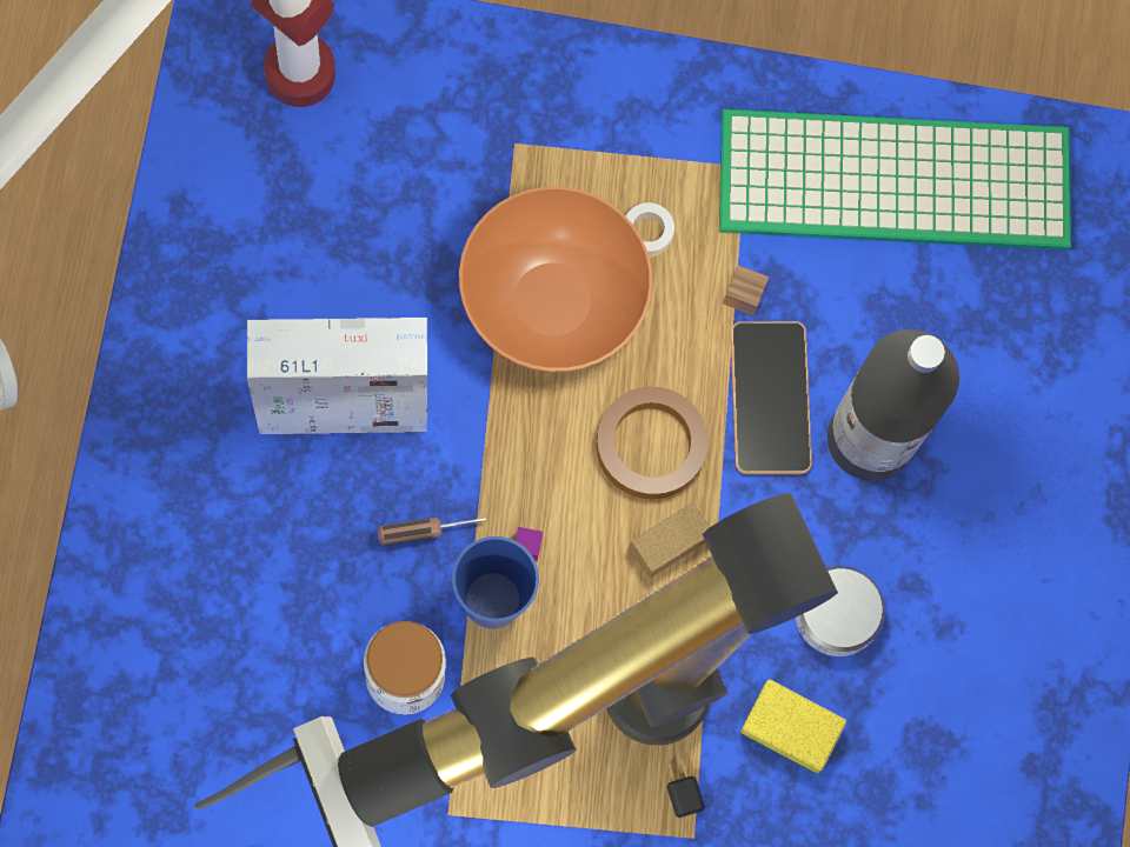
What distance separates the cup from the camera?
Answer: 8.6 ft
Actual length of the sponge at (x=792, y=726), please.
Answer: 0.3 ft
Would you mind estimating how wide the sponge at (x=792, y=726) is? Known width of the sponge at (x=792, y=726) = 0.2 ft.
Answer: 0.2 ft
